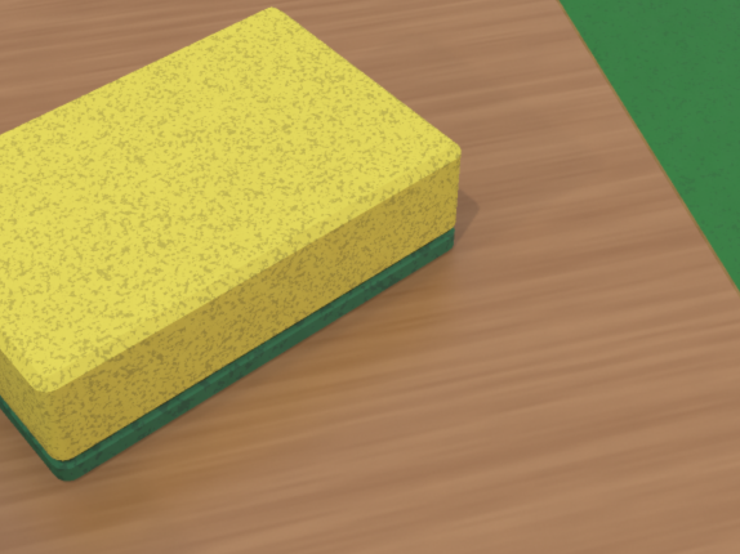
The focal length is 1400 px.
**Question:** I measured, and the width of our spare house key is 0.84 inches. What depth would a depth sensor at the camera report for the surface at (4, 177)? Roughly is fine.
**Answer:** 11 inches

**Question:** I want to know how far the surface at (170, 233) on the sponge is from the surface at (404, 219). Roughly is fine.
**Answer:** 2 inches

